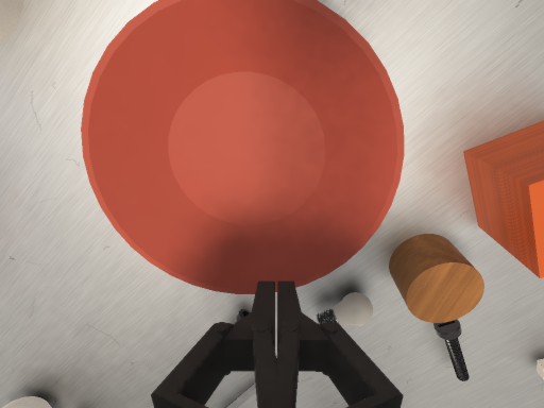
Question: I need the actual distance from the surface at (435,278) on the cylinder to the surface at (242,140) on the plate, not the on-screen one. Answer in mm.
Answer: around 119 millimeters

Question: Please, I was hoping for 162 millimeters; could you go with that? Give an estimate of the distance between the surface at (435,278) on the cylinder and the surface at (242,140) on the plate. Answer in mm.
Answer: around 119 millimeters

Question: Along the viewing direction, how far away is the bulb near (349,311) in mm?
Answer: around 191 millimeters

